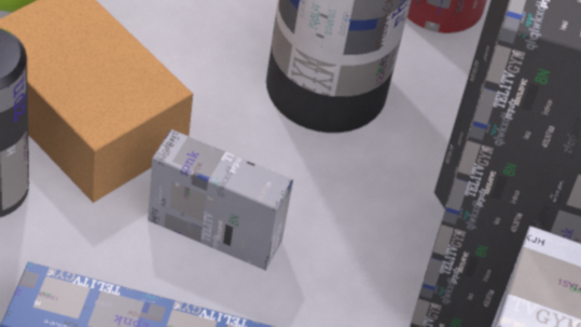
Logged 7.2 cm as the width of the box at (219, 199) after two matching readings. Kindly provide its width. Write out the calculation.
Real span ≈ 7.2 cm, as given
So the width is 7.2 cm.
